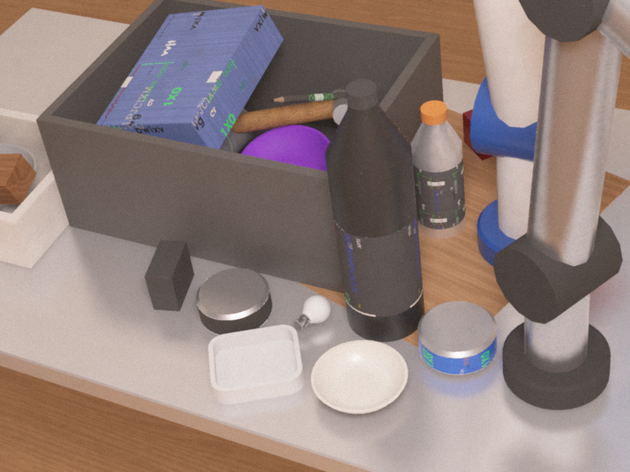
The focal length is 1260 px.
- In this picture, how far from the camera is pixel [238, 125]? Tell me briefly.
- Looks like 1.57 m.
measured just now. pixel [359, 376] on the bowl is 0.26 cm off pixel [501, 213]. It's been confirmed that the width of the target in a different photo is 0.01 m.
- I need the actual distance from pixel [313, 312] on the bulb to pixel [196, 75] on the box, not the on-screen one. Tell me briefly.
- They're about 0.32 m apart.
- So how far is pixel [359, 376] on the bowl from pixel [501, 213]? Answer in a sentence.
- I think there's been a mix-up: it looks like 0.26 m, not 0.26 cm.
